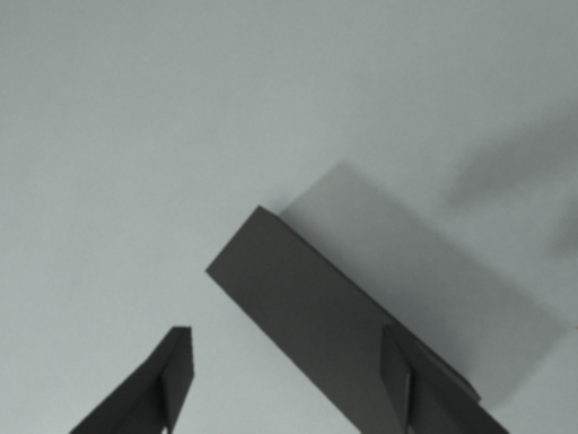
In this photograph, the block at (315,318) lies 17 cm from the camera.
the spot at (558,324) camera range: 17 cm
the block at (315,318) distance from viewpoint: 17 cm
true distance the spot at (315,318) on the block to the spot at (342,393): 3 cm
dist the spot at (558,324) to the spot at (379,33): 18 cm
